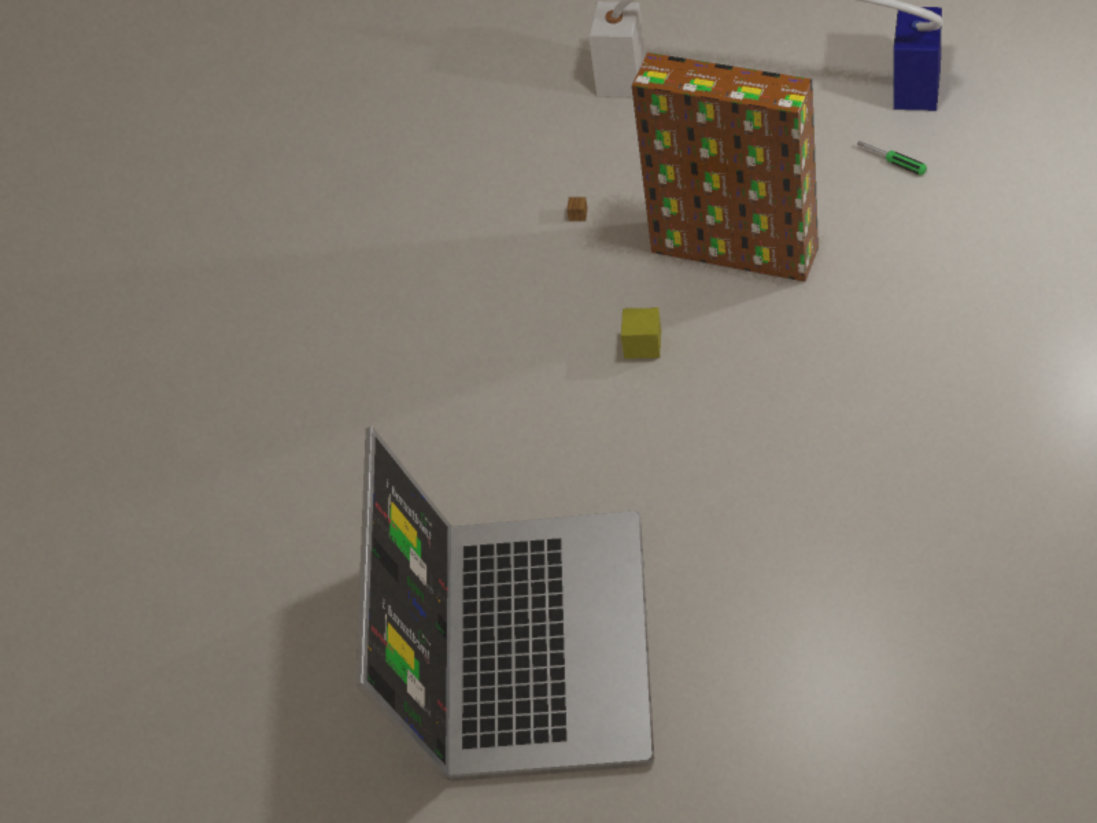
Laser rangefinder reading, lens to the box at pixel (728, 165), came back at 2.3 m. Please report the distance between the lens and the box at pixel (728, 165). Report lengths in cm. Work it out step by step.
Depth ≈ 230.0 cm (your figure)
There's nothing to calculate: the depth is 230.0 cm.
